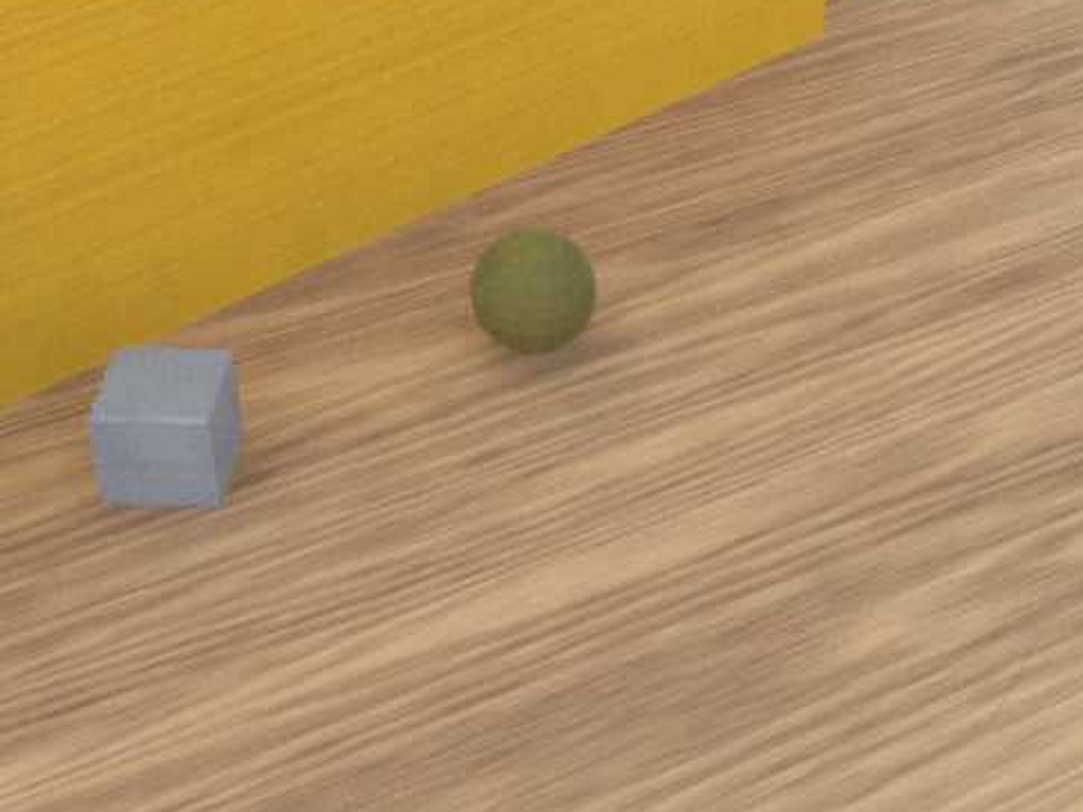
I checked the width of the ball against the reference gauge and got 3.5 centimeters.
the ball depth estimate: 57.8 centimeters
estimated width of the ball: 3.5 centimeters
